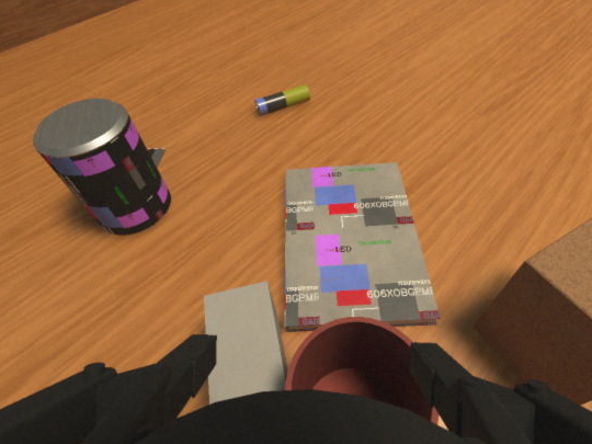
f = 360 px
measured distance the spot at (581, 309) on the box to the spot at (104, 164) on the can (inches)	13
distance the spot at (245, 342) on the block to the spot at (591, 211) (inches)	13.3
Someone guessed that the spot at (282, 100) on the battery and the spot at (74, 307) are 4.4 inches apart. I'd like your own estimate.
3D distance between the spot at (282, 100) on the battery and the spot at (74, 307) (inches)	12.5
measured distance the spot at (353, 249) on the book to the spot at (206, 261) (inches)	5.3
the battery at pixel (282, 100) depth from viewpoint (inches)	17.7
